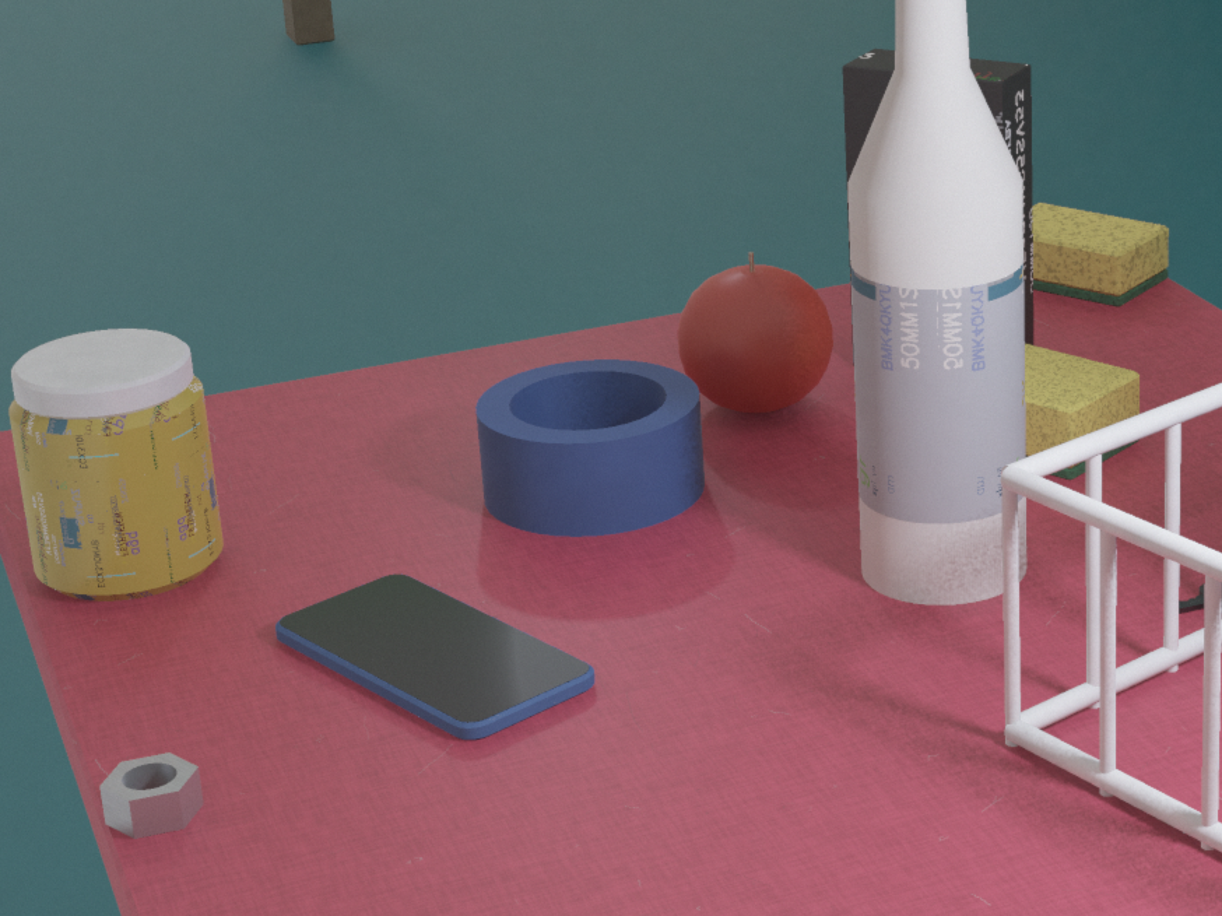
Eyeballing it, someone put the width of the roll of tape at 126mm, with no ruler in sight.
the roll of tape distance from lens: 1272mm
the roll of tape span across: 105mm
